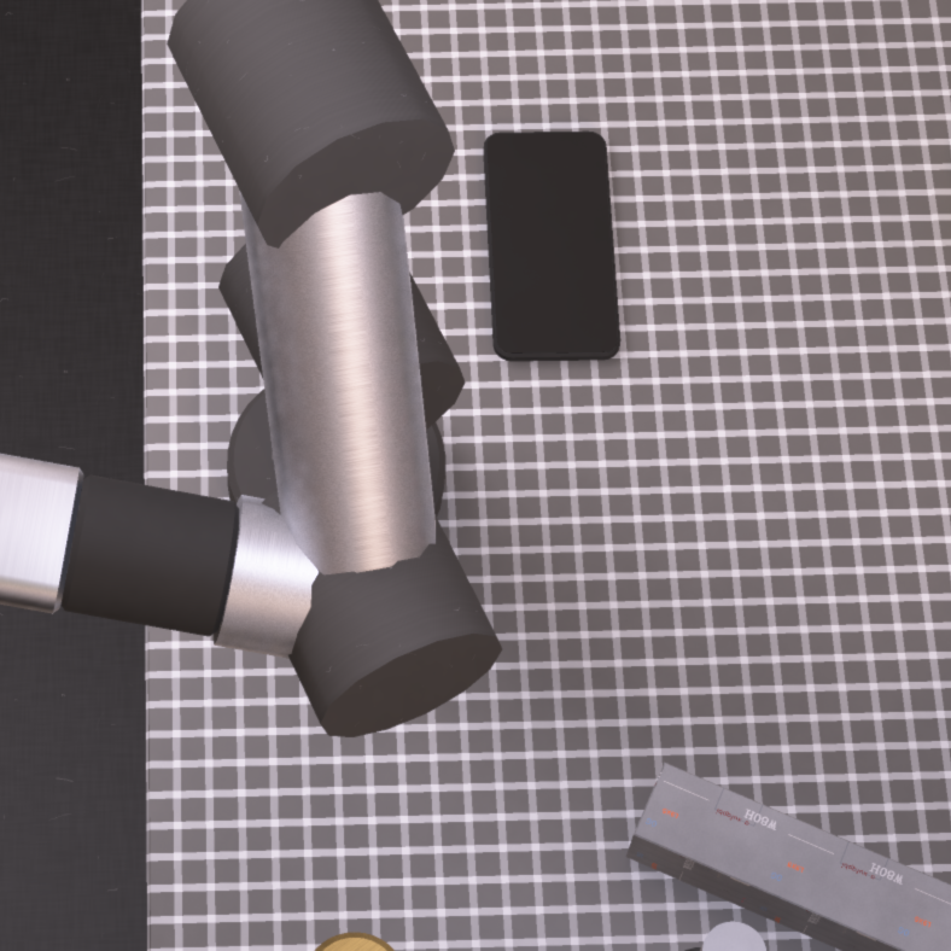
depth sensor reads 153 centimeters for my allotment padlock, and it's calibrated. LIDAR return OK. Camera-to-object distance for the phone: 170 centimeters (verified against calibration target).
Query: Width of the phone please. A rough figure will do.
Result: ~7 centimeters
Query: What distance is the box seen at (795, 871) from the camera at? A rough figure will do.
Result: ~151 centimeters
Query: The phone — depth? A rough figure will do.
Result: 170 centimeters
